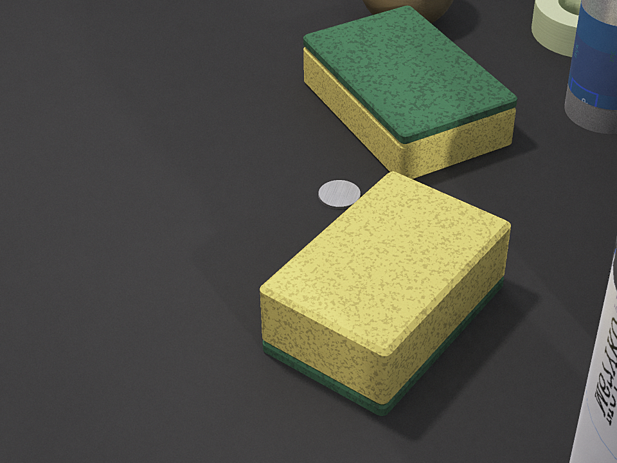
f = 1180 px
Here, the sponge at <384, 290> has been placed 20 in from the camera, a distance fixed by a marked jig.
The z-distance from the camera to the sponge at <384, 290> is 20 in.
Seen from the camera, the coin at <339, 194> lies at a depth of 24.4 in.
